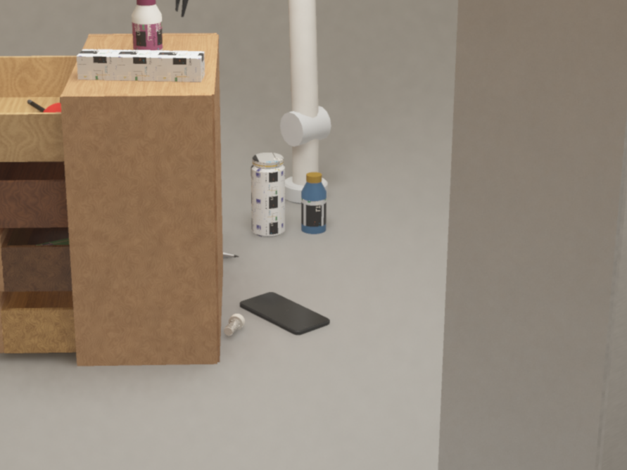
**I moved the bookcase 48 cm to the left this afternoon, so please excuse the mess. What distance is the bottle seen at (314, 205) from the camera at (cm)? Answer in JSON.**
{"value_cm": 267}

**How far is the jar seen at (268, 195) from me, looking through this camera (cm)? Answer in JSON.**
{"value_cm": 264}

